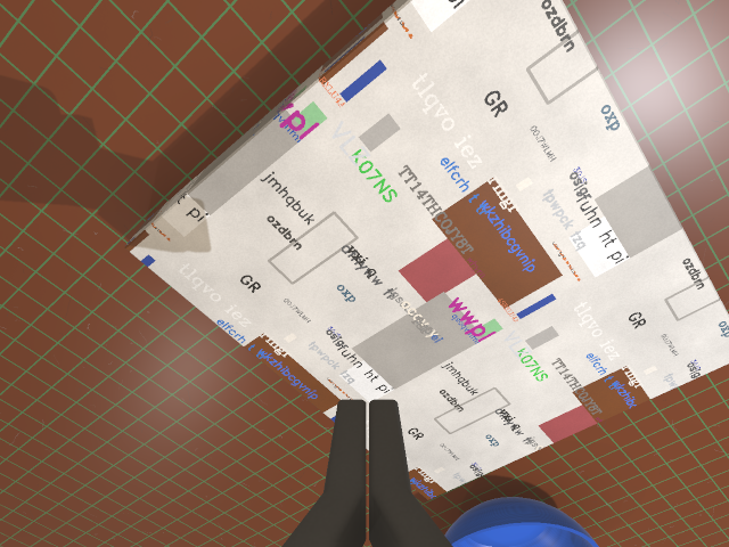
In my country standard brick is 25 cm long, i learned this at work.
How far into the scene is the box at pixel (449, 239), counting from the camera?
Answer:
Somewhere near 23 cm.
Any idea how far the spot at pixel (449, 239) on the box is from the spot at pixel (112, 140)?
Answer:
About 16 cm apart.
